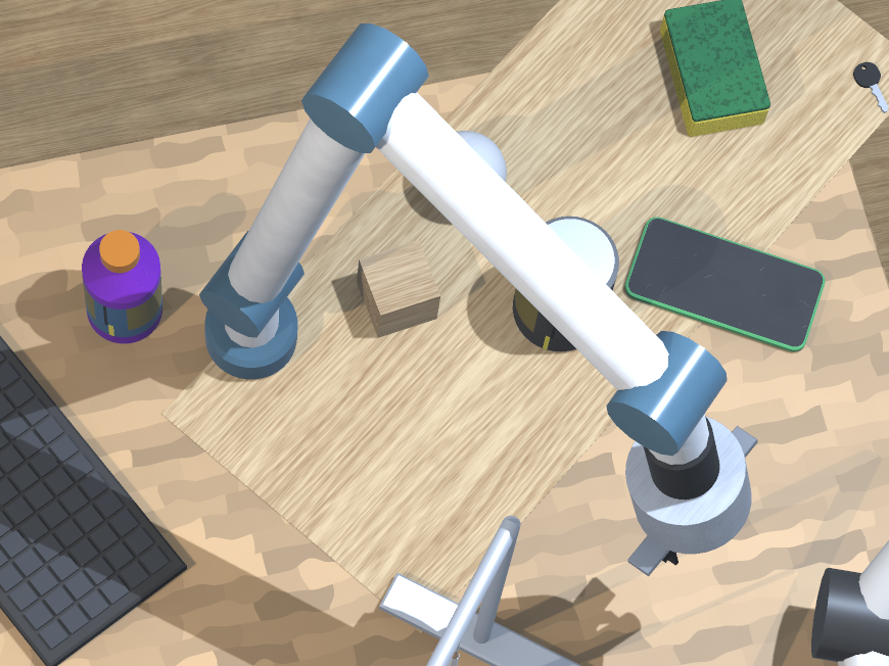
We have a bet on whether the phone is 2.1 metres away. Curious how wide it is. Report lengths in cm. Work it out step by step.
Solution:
Distance from the camera ≈ 260.9 cm
Edge pixels: (711, 325), (738, 243)
Apparent size = √((738 - 711)² + (325 - 243)²) = 86 px
Focal length ≈ 3260 px
Actual size = distance from the camera · apparent size / focal length = 260.9 · 86 / 3260 = 6.9 cm
